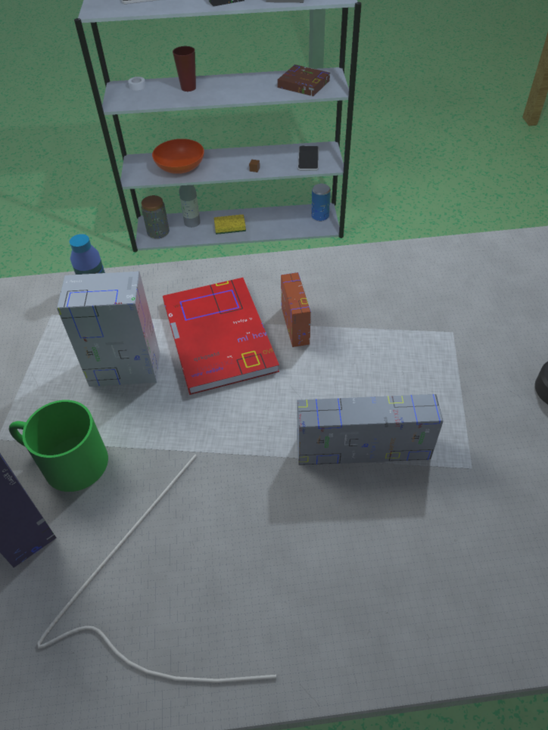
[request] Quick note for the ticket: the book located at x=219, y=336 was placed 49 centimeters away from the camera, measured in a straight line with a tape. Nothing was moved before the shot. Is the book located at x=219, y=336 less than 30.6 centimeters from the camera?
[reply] No.
